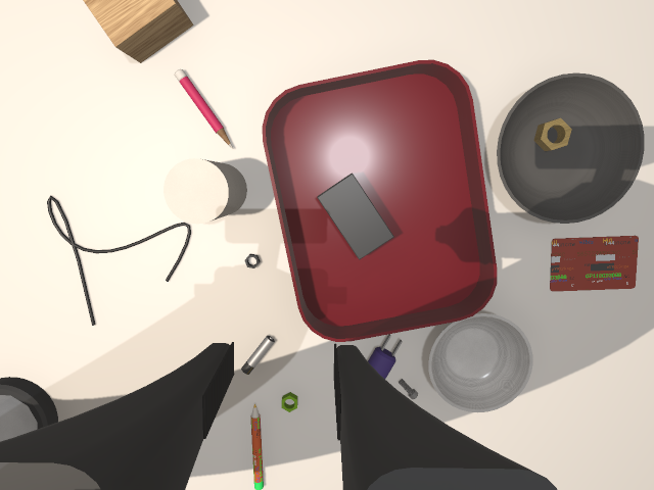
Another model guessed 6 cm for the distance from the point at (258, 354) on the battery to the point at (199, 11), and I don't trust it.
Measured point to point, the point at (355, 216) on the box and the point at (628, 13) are 31.6 cm apart.
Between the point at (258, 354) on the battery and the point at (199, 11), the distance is 33.1 cm.
